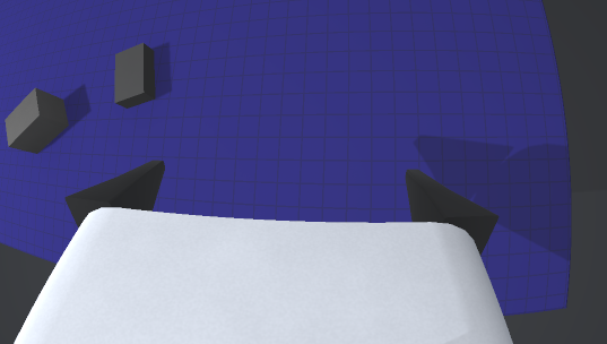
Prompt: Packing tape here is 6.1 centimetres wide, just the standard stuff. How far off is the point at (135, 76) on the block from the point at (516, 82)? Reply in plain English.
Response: 28.9 centimetres or so.

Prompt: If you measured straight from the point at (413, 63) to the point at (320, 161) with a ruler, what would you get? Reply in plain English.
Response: ~9.3 centimetres

